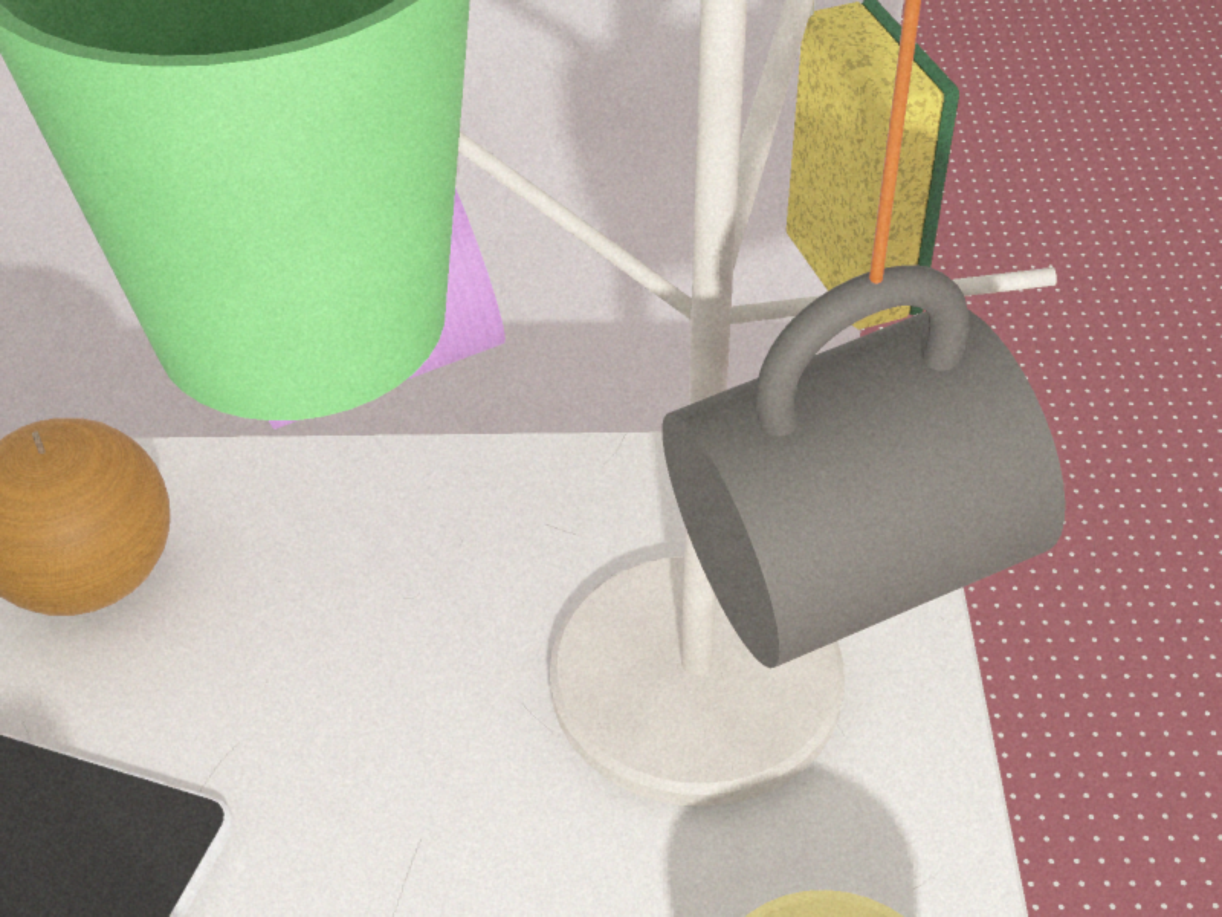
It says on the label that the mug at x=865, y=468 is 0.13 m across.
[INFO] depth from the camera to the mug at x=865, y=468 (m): 0.51
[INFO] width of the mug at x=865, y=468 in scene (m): 0.13
